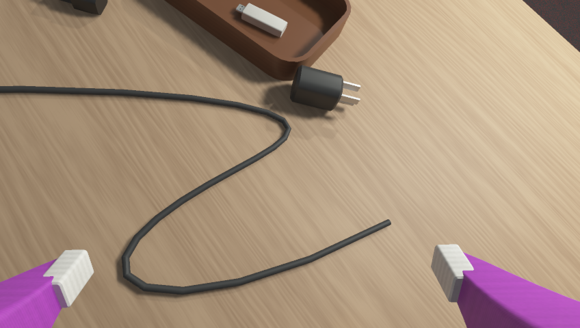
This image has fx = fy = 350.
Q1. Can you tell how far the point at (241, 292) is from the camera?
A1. Approx. 21.2 centimetres.

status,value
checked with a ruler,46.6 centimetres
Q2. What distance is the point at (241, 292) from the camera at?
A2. 46.6 centimetres.

